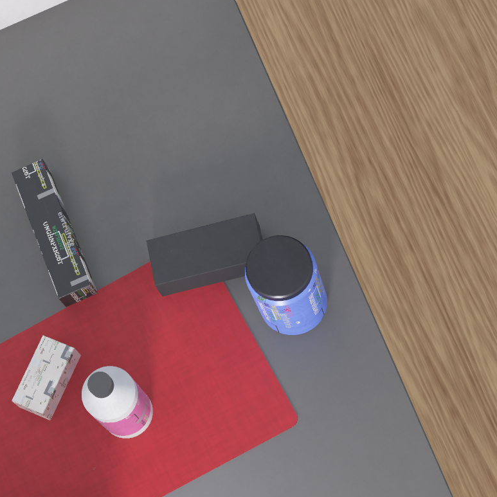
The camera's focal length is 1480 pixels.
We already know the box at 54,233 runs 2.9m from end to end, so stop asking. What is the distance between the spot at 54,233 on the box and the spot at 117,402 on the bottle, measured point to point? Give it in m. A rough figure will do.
Around 0.3m.
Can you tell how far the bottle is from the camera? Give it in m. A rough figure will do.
Around 1.8m.
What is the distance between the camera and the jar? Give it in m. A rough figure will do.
Around 1.8m.
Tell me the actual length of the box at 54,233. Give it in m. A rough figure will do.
I think there's been a mix-up: it looks like 0.2m, not 2.9m.
